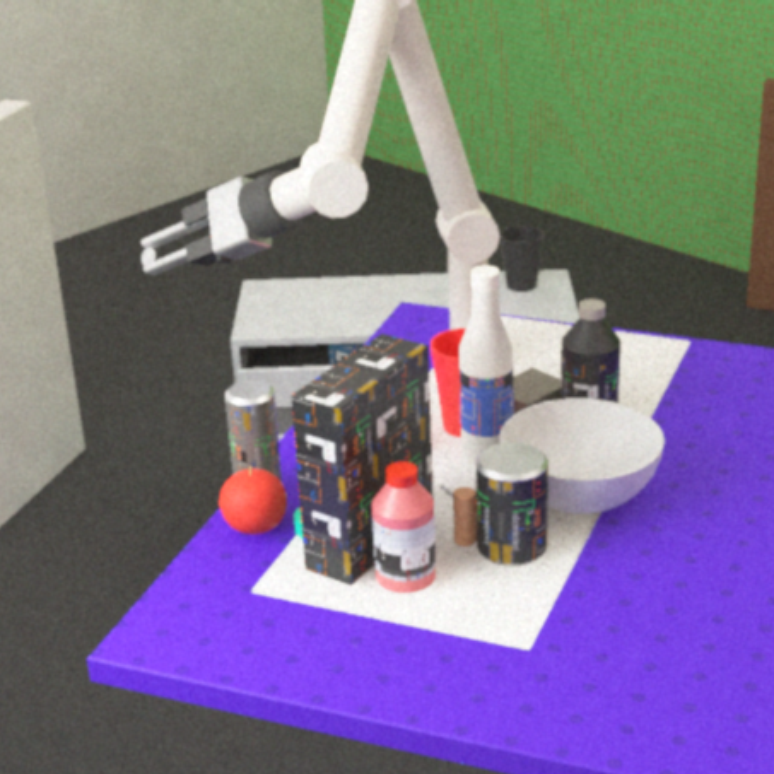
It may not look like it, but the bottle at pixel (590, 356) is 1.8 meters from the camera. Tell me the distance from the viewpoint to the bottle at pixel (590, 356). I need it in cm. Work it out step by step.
Distance ≈ 180.0 cm (given)
So the depth is 180.0 cm.
